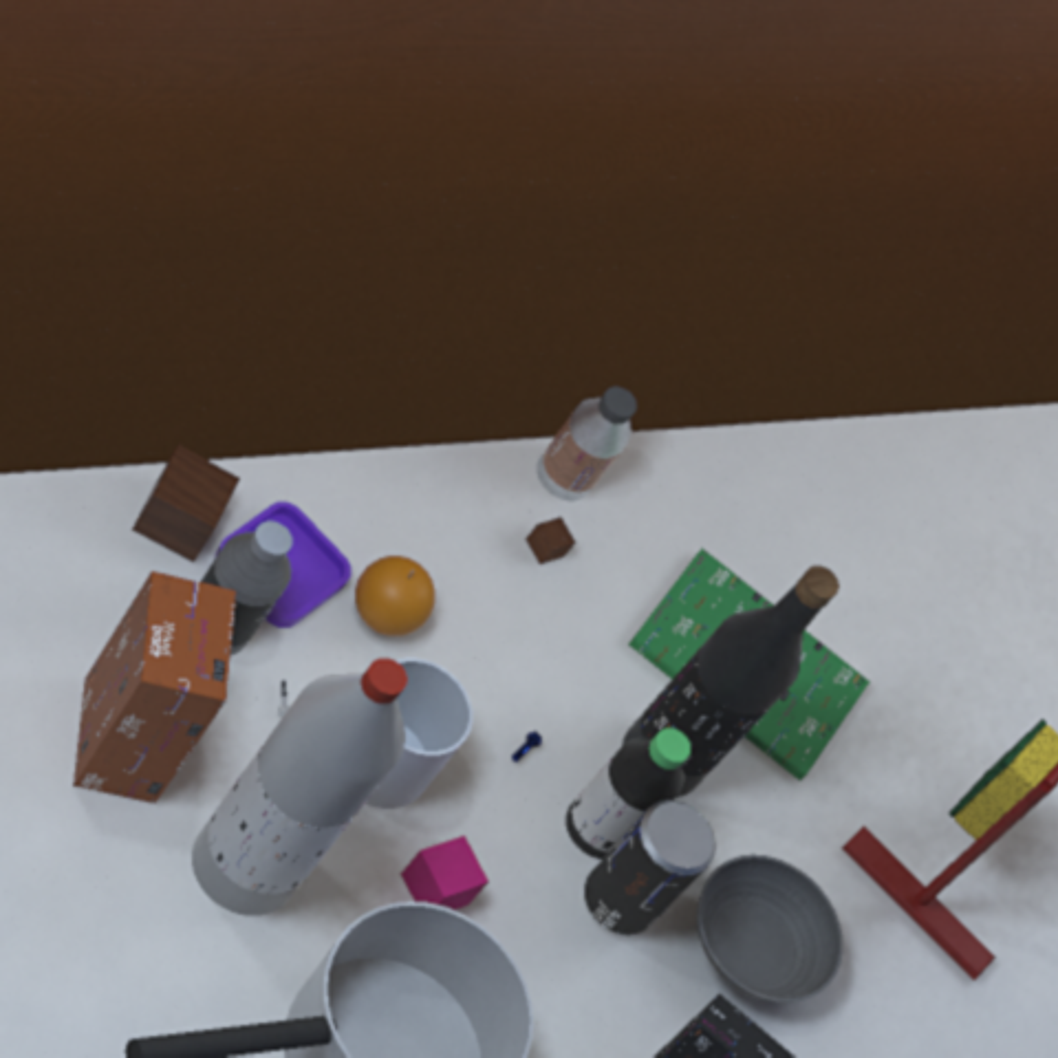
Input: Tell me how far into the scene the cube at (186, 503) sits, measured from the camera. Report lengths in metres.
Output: That's 2.9 metres.
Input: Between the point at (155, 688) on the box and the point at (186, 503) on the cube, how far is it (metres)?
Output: They're about 0.27 metres apart.
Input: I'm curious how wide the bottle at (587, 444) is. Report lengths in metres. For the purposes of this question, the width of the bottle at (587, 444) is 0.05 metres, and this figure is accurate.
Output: 0.05 metres
